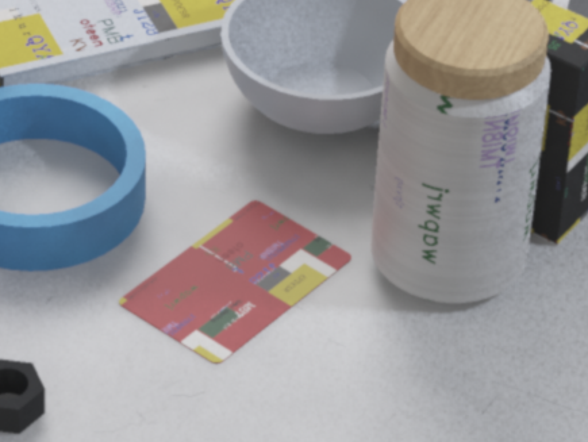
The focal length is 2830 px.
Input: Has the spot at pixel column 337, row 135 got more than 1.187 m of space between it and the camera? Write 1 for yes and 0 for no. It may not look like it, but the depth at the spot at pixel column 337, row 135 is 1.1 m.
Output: 0
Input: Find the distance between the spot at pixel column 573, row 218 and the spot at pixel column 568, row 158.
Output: 0.038 m
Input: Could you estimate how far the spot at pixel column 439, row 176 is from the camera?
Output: That's 0.985 m.
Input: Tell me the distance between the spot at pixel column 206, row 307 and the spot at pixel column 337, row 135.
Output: 0.111 m
